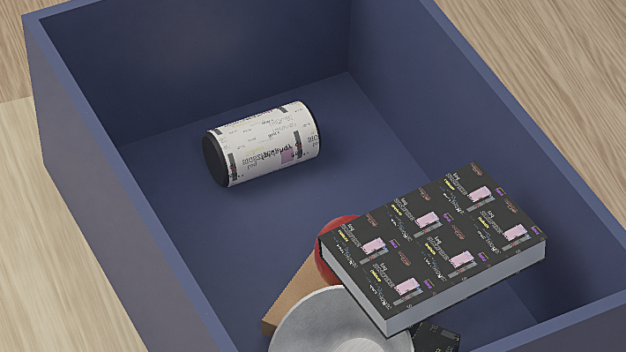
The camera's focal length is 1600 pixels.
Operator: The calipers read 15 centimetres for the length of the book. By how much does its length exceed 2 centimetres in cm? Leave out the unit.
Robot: 13
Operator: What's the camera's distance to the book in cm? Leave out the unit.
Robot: 123
